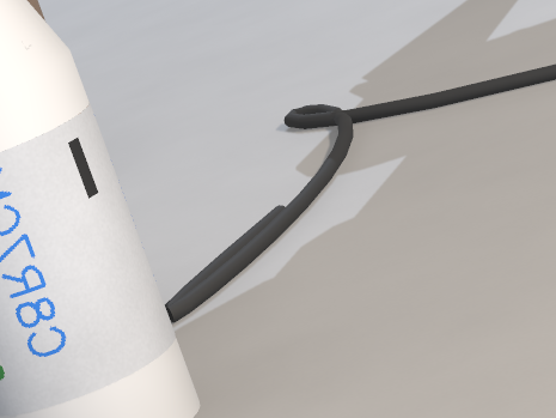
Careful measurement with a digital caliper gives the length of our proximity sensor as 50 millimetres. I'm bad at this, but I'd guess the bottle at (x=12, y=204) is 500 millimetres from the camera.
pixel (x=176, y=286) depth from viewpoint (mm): 748
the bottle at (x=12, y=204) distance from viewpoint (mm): 609
